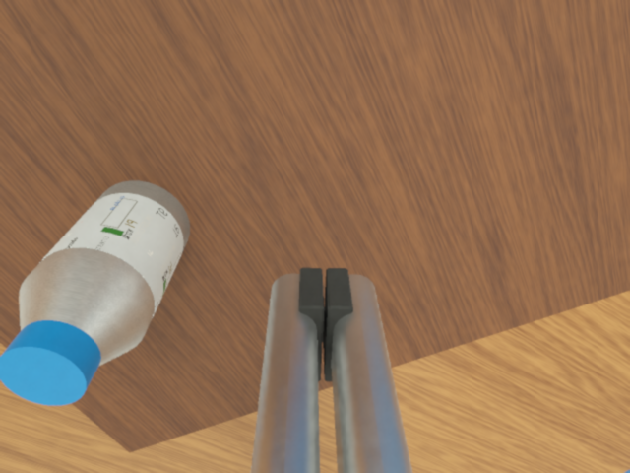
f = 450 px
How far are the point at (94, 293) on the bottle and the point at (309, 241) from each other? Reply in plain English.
The distance from the point at (94, 293) on the bottle to the point at (309, 241) is 0.119 m.

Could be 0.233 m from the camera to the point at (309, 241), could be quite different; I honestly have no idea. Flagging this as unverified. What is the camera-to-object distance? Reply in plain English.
The camera is separated from the point at (309, 241) by 0.256 m.

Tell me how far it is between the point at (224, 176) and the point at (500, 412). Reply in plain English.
Taking depth into account, the point at (224, 176) and the point at (500, 412) are 0.268 m apart.

